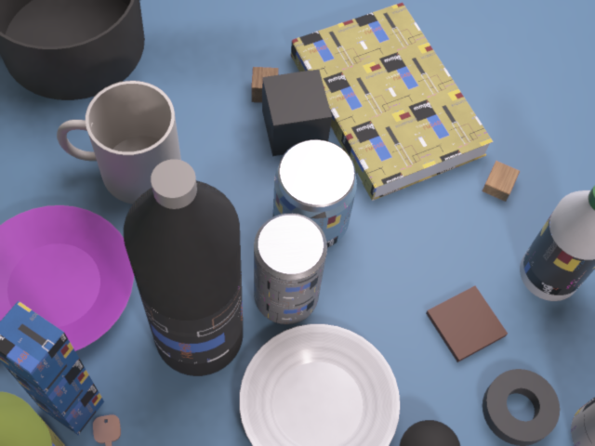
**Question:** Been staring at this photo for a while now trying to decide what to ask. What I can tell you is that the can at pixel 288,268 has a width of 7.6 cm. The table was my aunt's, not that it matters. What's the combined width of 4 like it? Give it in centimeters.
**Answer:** 30.4

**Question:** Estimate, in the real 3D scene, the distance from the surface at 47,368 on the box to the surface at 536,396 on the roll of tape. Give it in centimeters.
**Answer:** 54.9

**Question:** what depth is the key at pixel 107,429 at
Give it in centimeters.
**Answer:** 98.1

